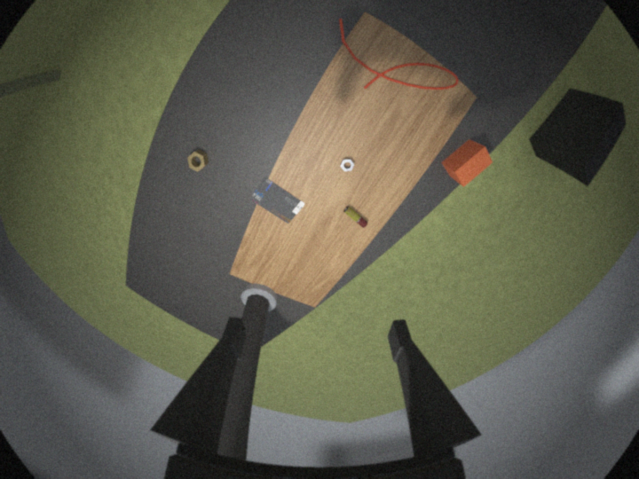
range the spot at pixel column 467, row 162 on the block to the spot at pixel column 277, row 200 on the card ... 331 millimetres
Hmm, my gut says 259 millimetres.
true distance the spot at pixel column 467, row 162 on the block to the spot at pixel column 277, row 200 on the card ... 331 millimetres
